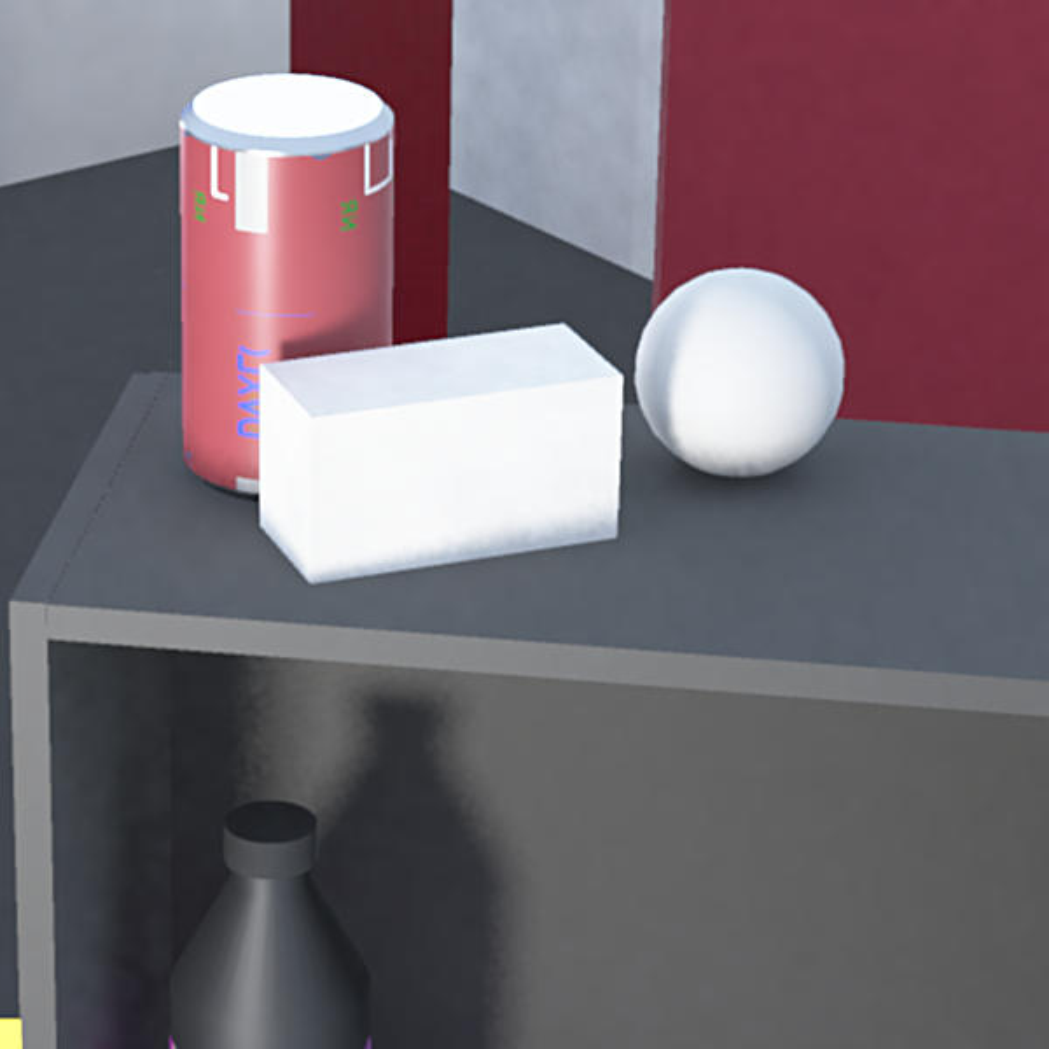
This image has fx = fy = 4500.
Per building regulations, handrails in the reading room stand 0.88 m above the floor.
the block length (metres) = 0.11
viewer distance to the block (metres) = 1.36
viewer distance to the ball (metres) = 1.4
